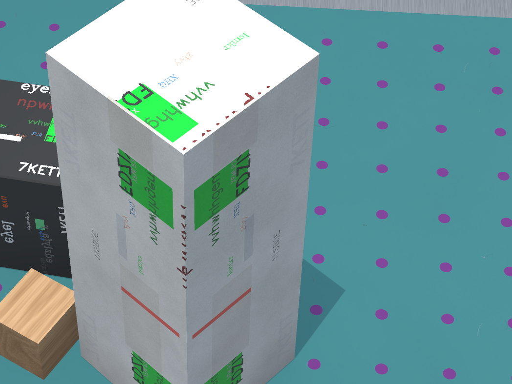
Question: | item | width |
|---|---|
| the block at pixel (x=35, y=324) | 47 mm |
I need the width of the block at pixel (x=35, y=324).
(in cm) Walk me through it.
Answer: Real size ≈ 4.7 cm, as given
There's nothing to calculate: the width is 4.7 cm.
